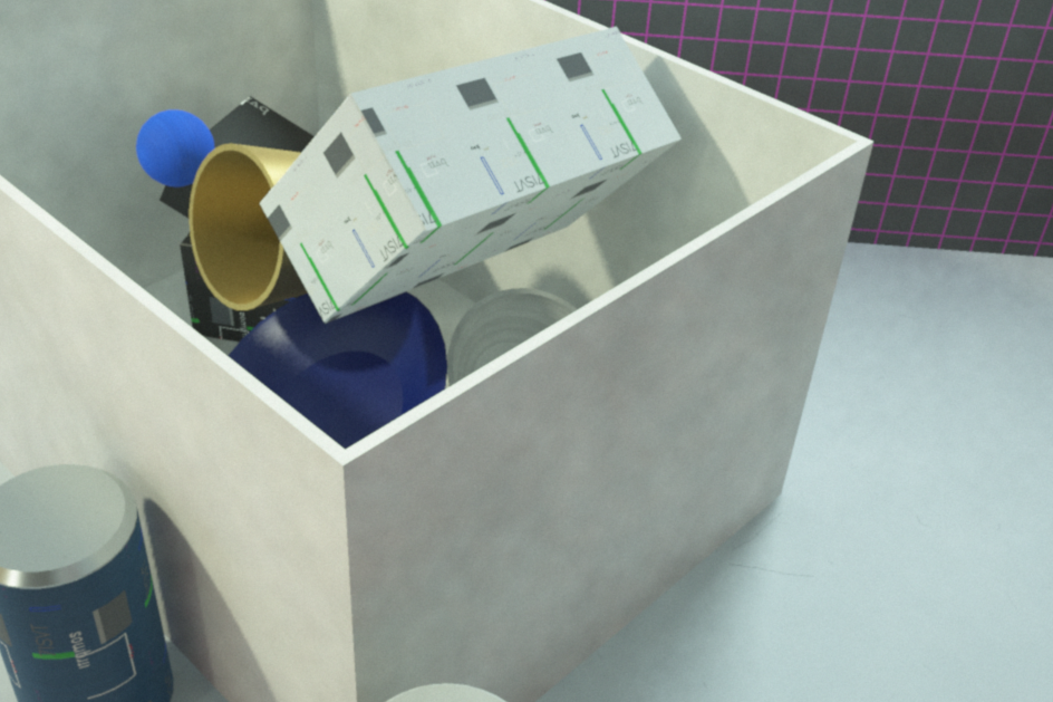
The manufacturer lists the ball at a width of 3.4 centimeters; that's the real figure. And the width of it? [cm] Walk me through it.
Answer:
Physical size ≈ 3.4 cm (from the question)
So the width is 3.4 cm.
